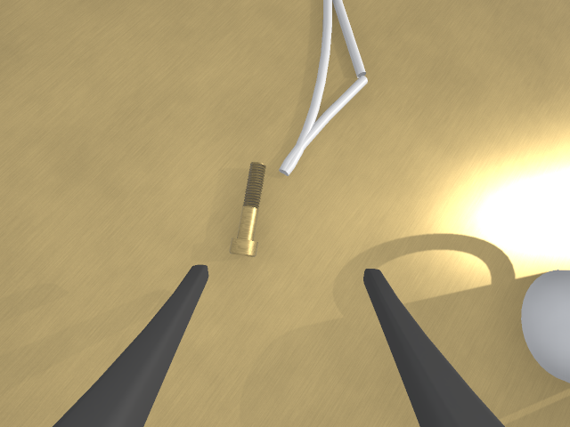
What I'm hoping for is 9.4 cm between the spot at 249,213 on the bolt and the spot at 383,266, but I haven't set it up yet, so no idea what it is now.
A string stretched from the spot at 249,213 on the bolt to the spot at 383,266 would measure 9.2 cm.
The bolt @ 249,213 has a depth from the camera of 14.7 cm.
